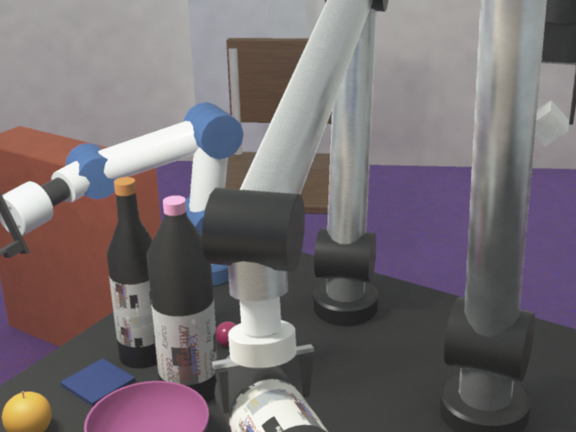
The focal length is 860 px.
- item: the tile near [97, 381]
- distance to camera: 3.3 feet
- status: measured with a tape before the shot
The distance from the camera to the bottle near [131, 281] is 3.2 feet.
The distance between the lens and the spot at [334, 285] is 3.6 feet.
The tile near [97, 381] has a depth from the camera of 3.3 feet.
